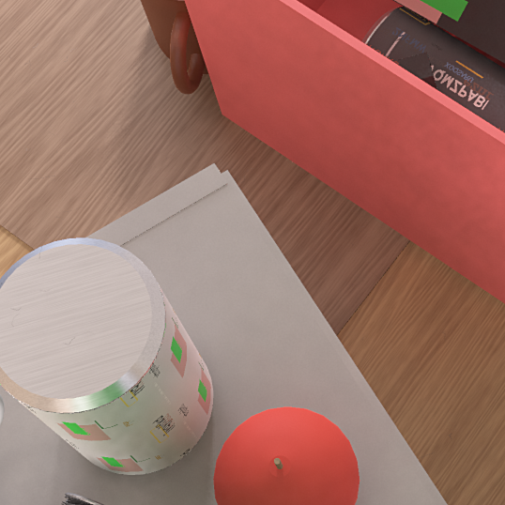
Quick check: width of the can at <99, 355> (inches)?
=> 2.5
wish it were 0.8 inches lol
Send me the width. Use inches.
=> 2.5
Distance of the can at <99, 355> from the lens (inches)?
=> 18.7
